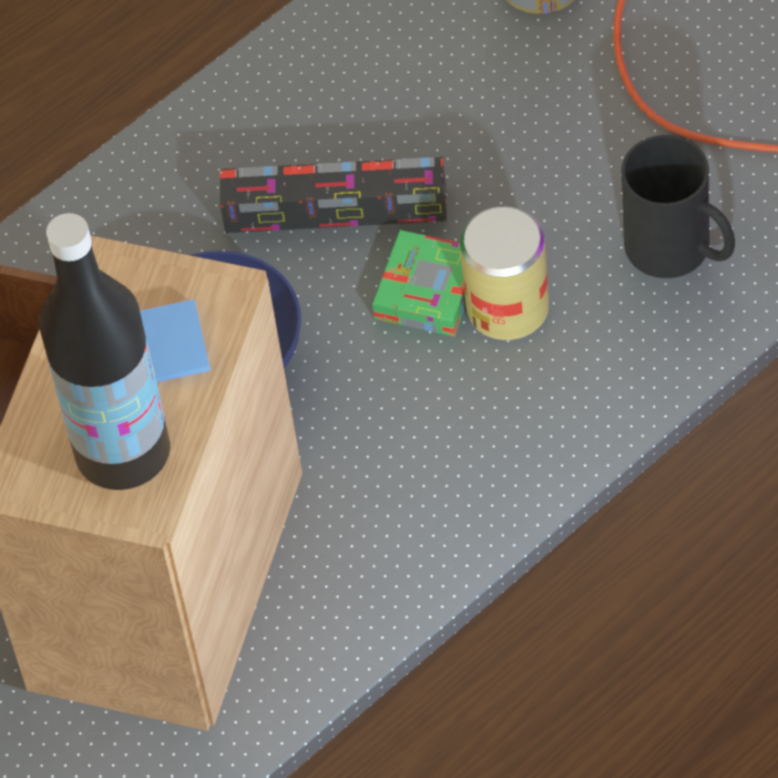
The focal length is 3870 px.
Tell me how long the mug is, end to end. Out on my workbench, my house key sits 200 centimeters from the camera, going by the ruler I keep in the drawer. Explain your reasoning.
Distance: about 345.1 cm
Edges: (642, 140), (690, 271)
Apparent size = sqrt((690 - 642)^2 + (271 - 140)^2) = 140 px
Actual size = distance * apparent size / focal length = 345.1 * 140 / 3870 = 12.5 cm
